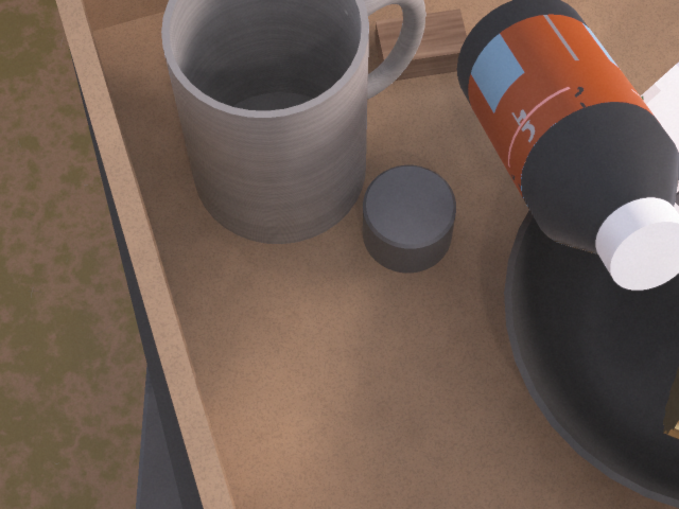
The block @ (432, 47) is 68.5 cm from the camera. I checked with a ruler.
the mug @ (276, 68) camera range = 66.9 cm
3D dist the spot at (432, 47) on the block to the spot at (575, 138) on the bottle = 19.4 cm
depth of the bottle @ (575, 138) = 50.6 cm
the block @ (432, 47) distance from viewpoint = 68.5 cm
